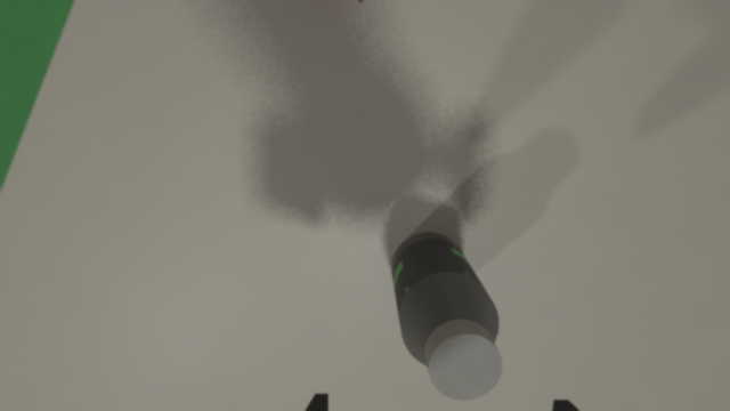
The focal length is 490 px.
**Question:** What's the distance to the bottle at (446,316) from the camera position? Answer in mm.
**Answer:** 211 millimetres

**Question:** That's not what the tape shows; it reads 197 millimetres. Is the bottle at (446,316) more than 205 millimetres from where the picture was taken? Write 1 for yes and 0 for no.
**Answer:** 0

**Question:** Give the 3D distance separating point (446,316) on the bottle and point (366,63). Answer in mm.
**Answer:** 142 millimetres

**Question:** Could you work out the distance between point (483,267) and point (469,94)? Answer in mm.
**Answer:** 101 millimetres

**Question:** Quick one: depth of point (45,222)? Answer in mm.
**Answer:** 282 millimetres

